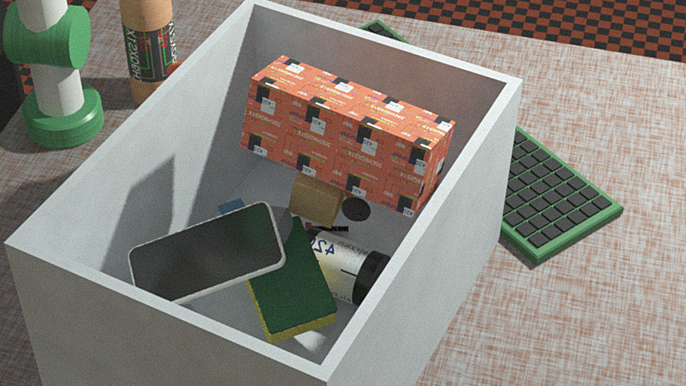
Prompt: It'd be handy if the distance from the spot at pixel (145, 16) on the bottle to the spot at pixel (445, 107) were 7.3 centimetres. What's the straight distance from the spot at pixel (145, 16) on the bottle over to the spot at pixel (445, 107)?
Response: 38.1 centimetres

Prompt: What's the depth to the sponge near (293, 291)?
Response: 112.4 centimetres

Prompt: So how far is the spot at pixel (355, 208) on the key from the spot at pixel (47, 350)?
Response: 30.6 centimetres

